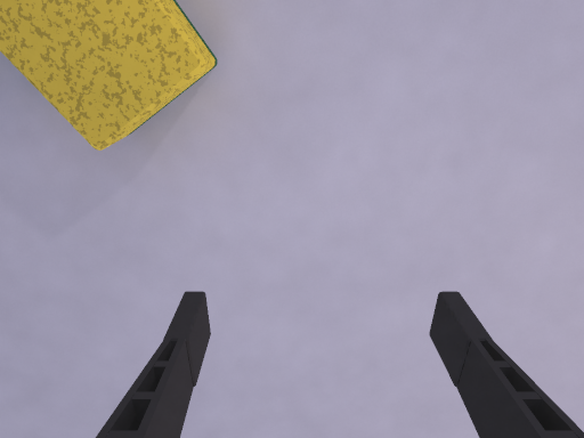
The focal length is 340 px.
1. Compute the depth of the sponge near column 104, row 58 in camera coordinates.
137 millimetres
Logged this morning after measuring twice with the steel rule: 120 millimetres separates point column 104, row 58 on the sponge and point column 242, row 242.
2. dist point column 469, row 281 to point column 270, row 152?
163 millimetres
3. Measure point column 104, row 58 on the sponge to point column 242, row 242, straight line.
120 millimetres
